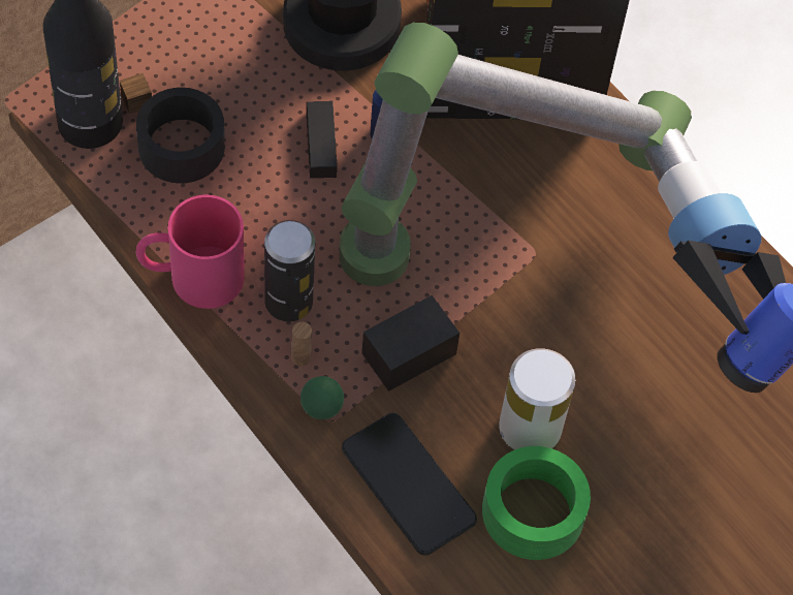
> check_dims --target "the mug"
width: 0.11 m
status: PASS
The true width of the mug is 0.11 m.
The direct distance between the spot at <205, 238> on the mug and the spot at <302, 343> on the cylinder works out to 0.18 m.
